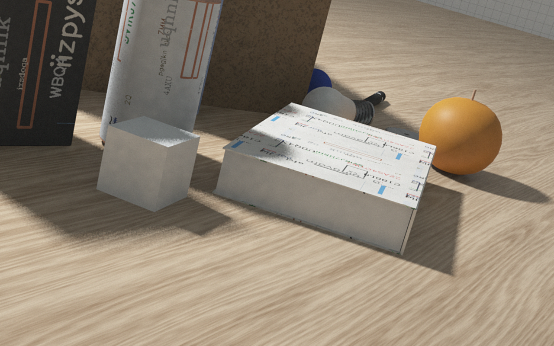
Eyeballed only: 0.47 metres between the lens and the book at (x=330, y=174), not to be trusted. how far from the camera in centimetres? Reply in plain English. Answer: Estimated at 53.3 cm.
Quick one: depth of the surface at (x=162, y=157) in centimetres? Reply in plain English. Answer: Roughly 47.7 cm.
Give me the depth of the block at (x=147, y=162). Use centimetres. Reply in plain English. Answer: About 48.1 cm.
